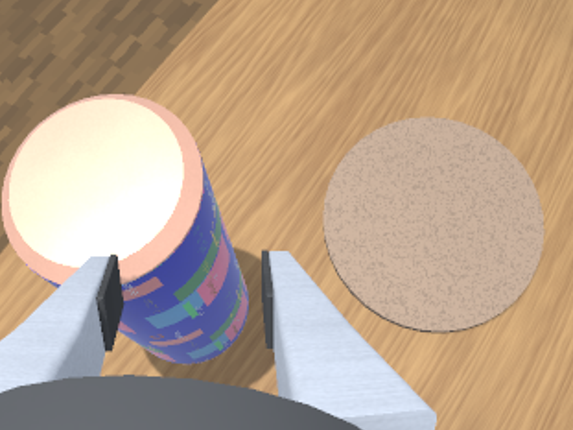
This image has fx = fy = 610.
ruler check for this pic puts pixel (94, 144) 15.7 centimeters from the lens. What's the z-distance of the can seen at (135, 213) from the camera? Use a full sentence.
The camera sees the can seen at (135, 213) at a depth of 14.9 centimeters.

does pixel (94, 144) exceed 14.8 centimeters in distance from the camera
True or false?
True.

